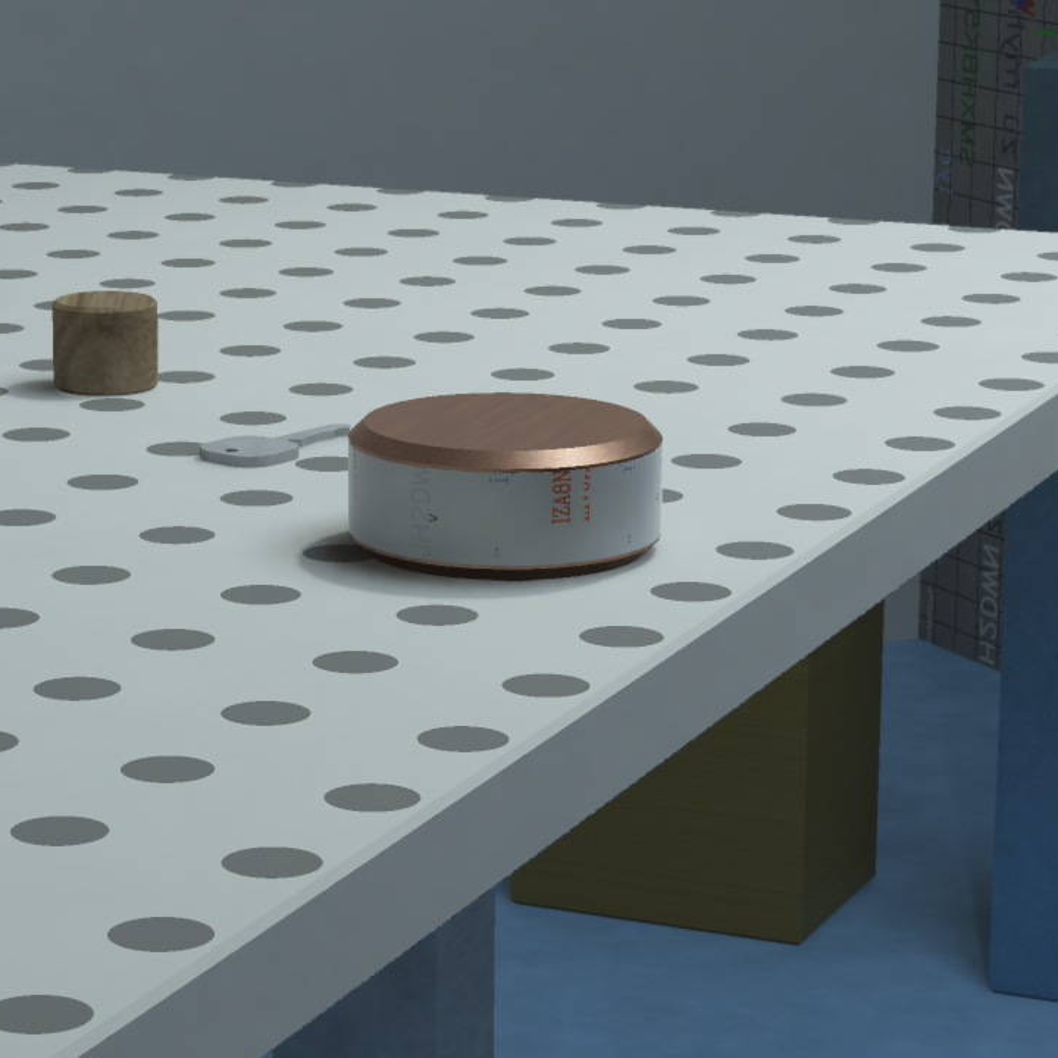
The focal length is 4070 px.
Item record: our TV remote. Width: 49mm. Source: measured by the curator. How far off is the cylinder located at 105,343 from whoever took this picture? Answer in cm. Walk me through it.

Actual size ≈ 3.3 cm
Edges: (53, 343), (156, 343)
Apparent size = 156 - 53 = 103 px
Depth = focal length × actual size / apparent size = 4070 × 3.3 / 103 = 130.4 cm
